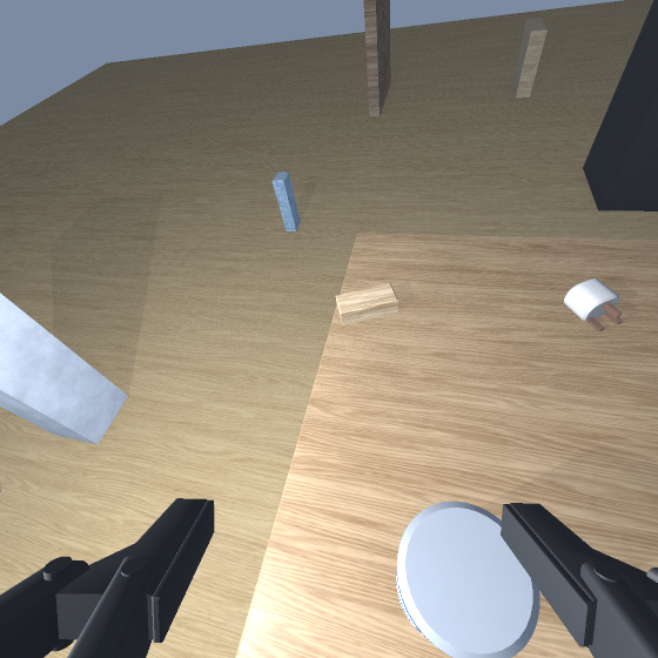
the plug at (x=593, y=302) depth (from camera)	36.7 centimetres.
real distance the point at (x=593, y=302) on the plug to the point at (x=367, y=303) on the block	23.5 centimetres.
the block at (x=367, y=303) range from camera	42 centimetres.
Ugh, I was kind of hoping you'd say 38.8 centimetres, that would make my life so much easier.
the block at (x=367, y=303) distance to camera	42 centimetres.
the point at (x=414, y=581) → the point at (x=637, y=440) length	26.6 centimetres.
